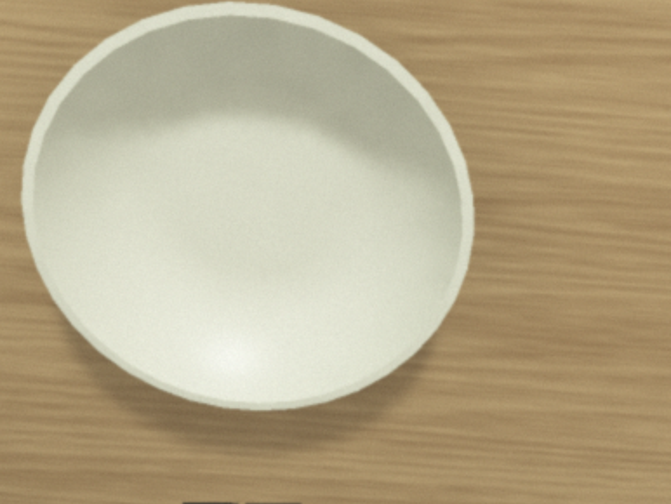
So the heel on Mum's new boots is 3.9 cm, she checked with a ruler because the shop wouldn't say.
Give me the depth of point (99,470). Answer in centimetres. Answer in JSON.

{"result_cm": 30.6}

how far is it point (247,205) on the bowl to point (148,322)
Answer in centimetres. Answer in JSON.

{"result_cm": 4.8}

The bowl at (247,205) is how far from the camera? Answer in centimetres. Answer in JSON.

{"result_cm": 24.8}

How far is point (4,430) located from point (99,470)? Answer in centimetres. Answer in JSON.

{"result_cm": 3.8}

